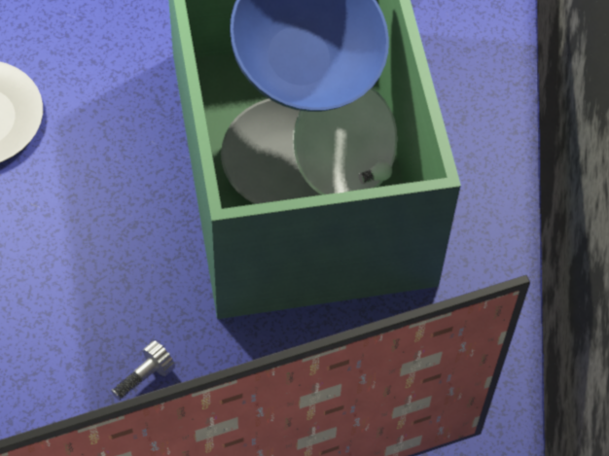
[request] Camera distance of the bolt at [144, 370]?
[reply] 1.638 m, roughly.
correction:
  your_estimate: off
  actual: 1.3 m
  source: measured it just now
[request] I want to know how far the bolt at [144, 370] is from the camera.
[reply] The stated value is 1.3 m.
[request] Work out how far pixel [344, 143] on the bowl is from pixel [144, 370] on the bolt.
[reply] Straight line: 0.286 m.
